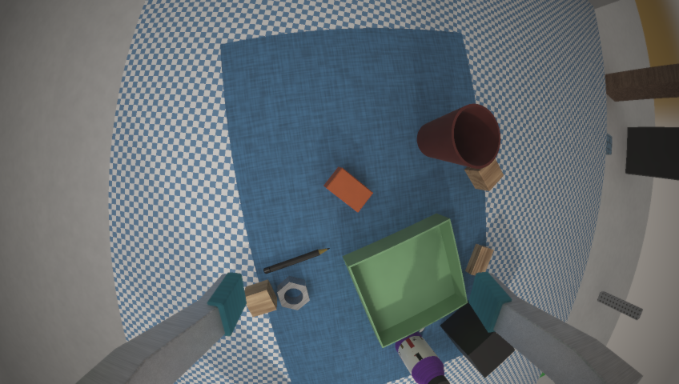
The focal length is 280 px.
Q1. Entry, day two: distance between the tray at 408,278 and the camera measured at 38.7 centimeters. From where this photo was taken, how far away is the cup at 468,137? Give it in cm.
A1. 32.6

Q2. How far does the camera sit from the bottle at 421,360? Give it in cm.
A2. 33.3

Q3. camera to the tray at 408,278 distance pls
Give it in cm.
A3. 38.7

